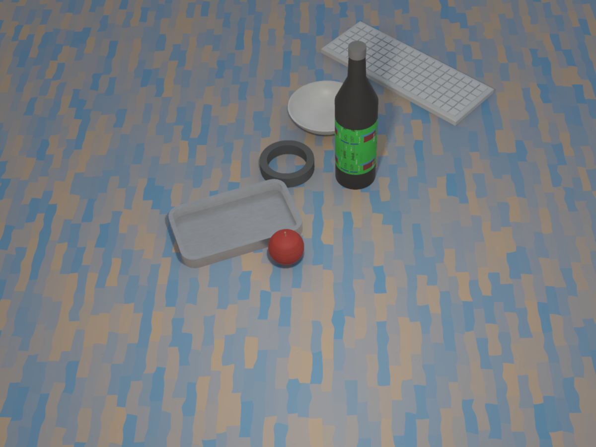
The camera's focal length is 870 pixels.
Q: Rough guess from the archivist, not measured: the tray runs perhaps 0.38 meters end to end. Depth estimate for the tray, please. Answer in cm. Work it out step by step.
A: Actual span ≈ 22.4 cm
Opposite edges: (175, 240), (295, 204)
Apparent span = √((295 - 175)² + (240 - 204)²) = 125 px
Distance = focal length × actual span / apparent span = 870 × 22.4 / 125 = 155.9 cm
